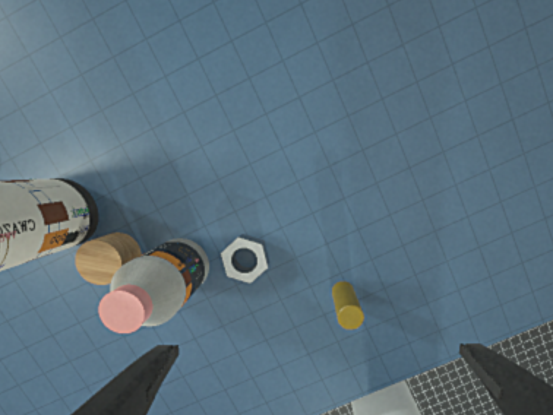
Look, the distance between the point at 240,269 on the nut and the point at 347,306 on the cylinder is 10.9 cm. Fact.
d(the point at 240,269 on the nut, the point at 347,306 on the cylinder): 10.9 cm
